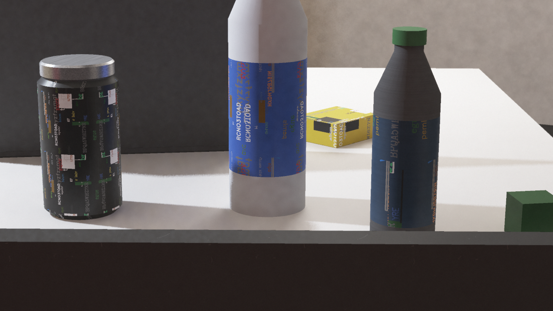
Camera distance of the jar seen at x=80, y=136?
37.6 inches.
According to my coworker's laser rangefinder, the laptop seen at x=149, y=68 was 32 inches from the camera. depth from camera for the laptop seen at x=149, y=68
32 inches.
